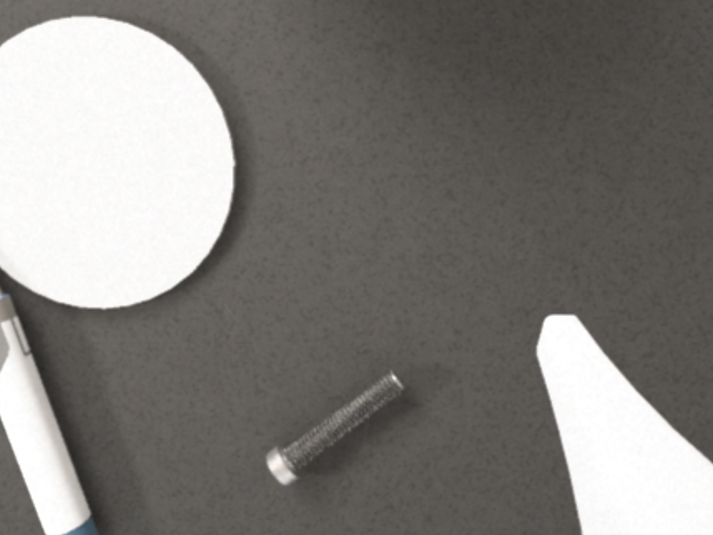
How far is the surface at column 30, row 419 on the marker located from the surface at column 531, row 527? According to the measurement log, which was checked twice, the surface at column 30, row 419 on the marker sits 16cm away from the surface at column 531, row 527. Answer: 16cm
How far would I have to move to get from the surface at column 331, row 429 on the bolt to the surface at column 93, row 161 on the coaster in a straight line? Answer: It comes to 10.8cm.
